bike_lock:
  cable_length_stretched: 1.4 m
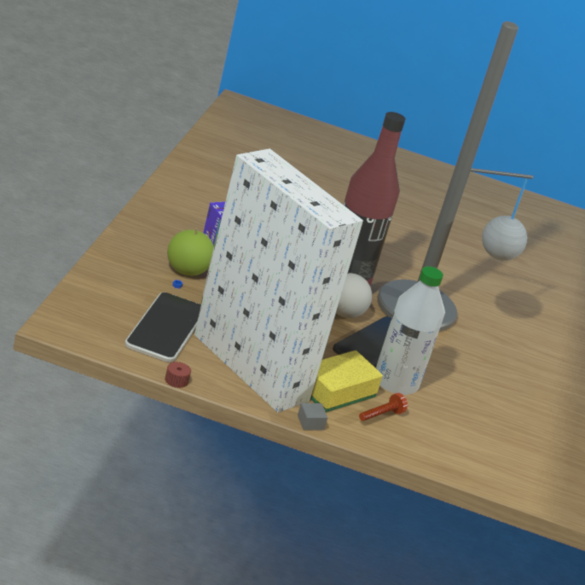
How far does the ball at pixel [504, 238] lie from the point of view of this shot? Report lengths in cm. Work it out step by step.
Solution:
Real size: about 6.5 cm
Edges: (482, 238), (526, 238)
Apparent size = 526 - 482 = 44 px
Focal length: about 1370 px
Distance = focal length * real size / apparent size = 1370 * 6.5 / 44 = 202.4 cm
